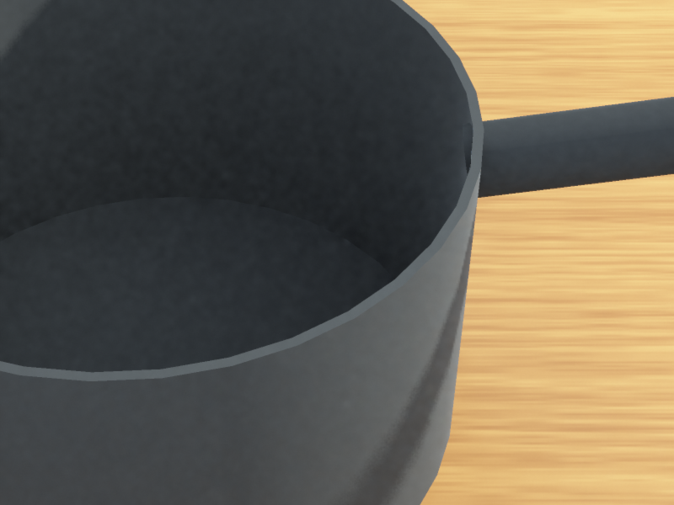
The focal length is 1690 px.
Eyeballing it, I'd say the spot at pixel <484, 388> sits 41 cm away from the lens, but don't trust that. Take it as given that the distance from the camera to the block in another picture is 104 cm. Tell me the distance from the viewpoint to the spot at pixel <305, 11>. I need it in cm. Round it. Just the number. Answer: 56
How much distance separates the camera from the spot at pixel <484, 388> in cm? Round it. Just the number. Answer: 56
